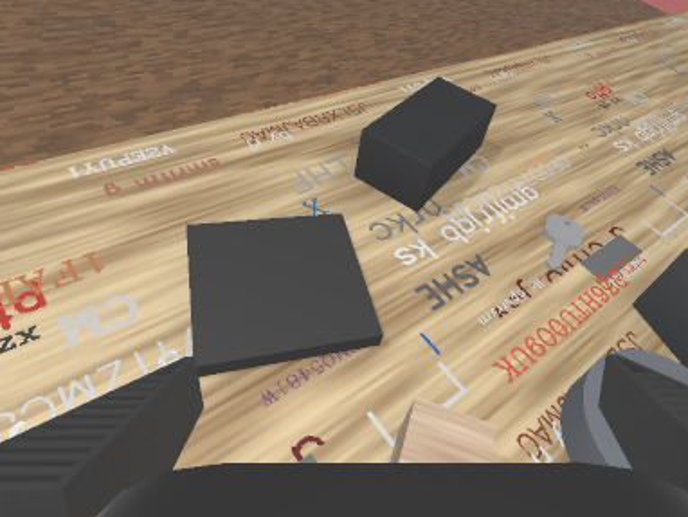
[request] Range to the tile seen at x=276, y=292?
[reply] I'd say 0.198 m.
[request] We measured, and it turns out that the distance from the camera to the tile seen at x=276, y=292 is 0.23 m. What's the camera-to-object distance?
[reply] 0.23 m, going by the figure you gave.
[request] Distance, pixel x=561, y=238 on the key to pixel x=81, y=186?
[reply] Straight line: 0.286 m.
